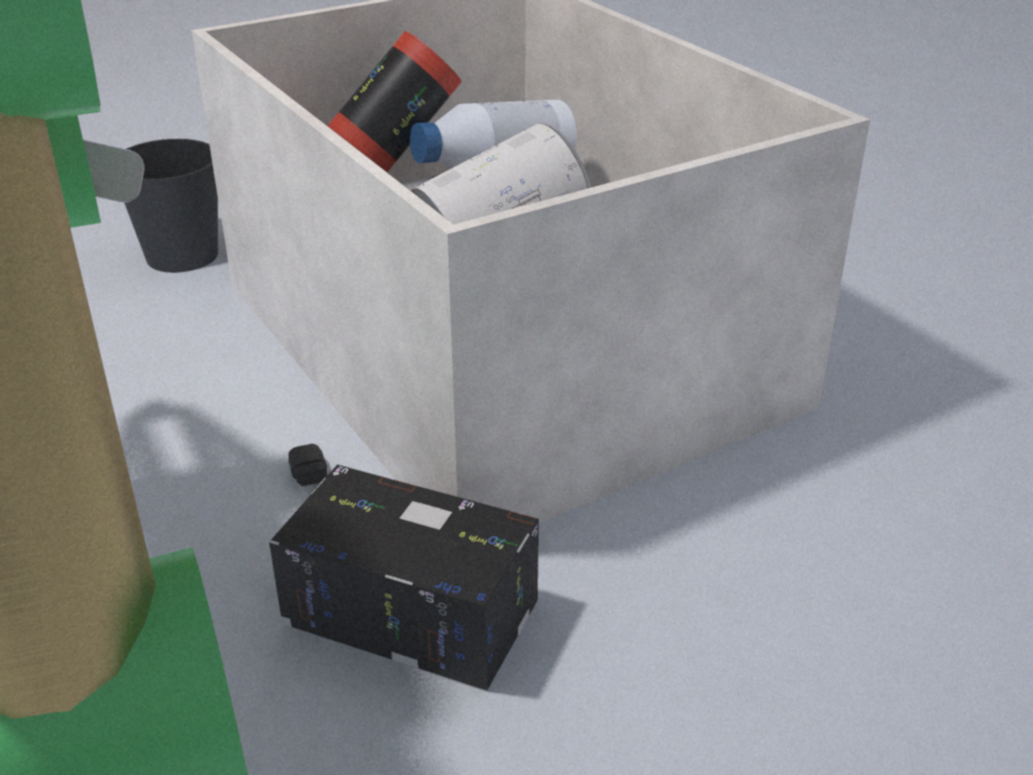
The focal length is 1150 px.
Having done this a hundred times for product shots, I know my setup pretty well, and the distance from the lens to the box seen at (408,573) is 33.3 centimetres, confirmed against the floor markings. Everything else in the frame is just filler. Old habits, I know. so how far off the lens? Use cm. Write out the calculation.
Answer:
Depth = 33.3 cm, as given
So the depth is 33.3 cm.
